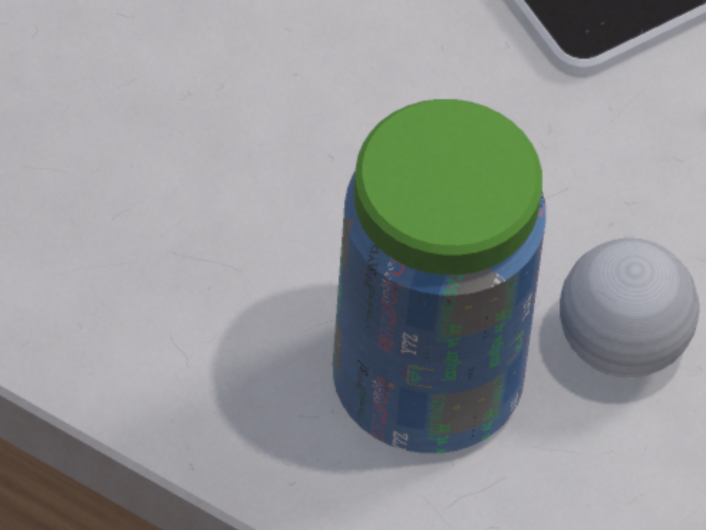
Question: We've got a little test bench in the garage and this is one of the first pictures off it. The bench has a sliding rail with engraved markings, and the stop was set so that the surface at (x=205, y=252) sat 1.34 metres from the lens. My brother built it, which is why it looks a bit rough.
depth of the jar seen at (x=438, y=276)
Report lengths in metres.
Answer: 1.24 metres

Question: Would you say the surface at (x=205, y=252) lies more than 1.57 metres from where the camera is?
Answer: no

